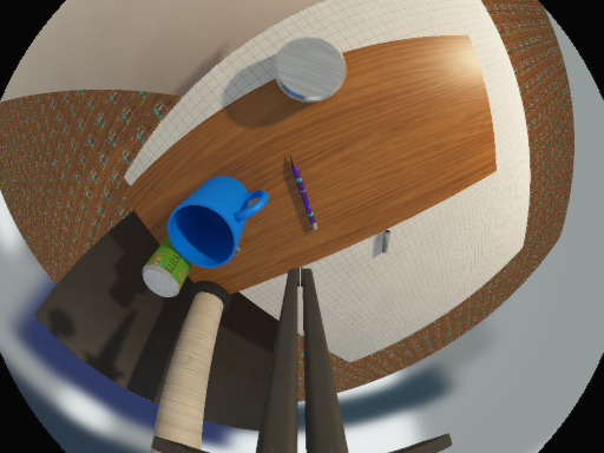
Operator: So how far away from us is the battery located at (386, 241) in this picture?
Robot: 33.3 cm
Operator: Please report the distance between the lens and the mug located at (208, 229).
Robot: 28.2 cm
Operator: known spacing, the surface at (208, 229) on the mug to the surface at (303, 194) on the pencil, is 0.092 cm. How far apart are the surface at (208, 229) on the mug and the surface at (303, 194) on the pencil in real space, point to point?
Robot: It looks closer to 15.1 cm, so I'd double-check that 0.092 cm.
